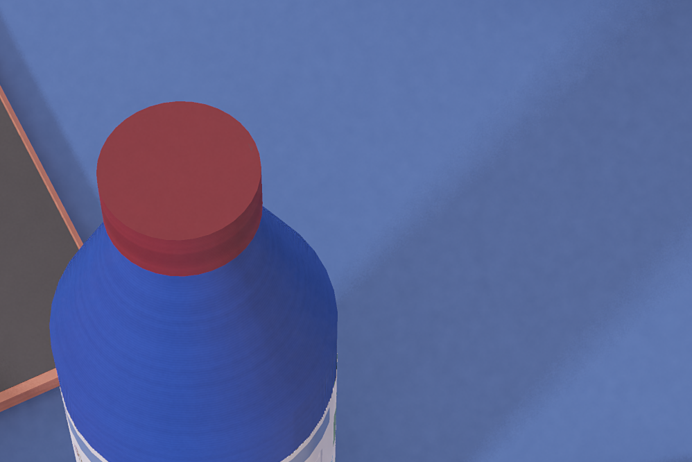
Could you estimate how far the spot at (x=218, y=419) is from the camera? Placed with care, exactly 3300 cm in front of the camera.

3300 cm can't be right. It looks like about 41.7 cm.

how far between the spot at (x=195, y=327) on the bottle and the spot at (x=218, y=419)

Around 2.3 cm

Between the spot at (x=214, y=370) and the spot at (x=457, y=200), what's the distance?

Around 20.6 cm

